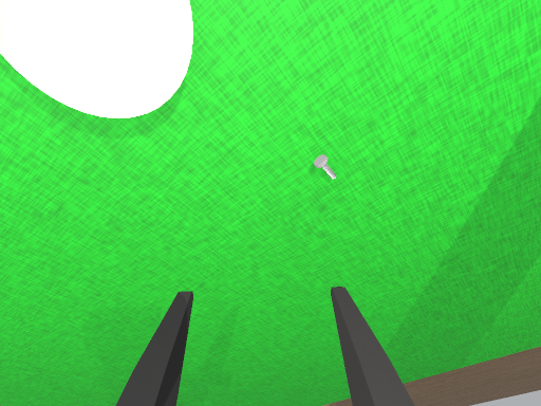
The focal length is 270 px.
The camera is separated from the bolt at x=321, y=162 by 10.4 inches.
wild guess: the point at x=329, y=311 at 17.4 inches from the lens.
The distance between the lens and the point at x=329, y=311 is 17.9 inches.
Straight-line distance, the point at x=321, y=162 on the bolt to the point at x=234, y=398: 27.8 inches.
